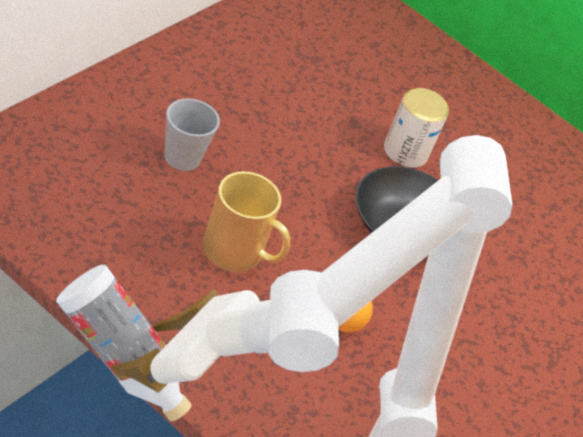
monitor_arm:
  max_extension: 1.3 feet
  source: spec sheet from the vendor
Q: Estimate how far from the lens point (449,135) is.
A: 7.2 feet from the camera.
